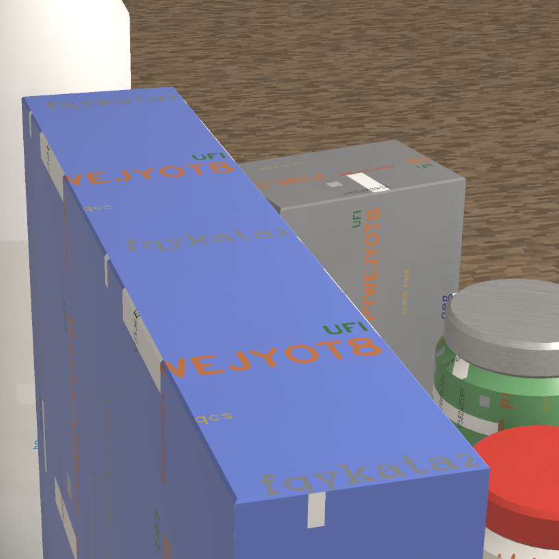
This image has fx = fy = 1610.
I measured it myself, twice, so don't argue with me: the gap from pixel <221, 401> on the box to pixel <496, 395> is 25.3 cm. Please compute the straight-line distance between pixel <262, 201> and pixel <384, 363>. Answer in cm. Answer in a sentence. In the real scene, pixel <262, 201> and pixel <384, 363> are separated by 11.7 cm, point to point.
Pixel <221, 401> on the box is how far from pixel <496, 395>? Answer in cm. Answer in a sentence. The Euclidean distance from pixel <221, 401> on the box to pixel <496, 395> measures 25.3 cm.
